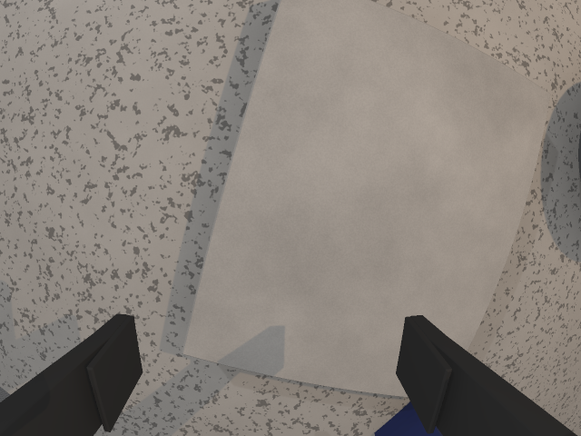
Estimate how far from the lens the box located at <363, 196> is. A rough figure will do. 16 centimeters
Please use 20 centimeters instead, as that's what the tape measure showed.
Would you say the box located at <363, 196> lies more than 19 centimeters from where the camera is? Yes
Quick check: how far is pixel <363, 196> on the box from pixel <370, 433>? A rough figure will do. 22 centimeters
